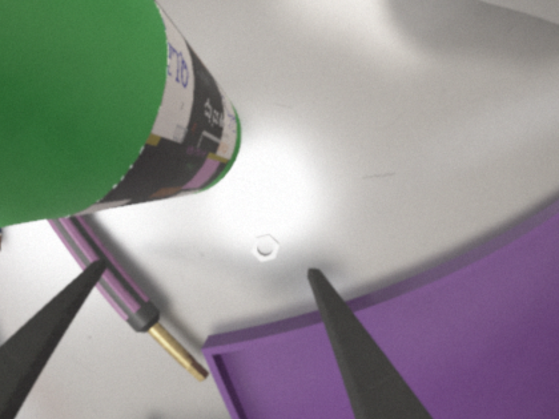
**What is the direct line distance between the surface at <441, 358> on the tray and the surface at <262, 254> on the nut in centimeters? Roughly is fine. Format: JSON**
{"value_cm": 10}

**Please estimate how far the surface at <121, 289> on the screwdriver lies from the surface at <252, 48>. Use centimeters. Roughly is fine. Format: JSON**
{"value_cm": 12}

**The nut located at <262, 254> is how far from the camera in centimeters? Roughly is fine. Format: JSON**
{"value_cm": 12}

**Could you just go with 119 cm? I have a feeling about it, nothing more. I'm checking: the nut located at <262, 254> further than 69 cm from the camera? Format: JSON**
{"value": false}

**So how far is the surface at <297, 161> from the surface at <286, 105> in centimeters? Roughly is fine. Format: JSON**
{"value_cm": 2}

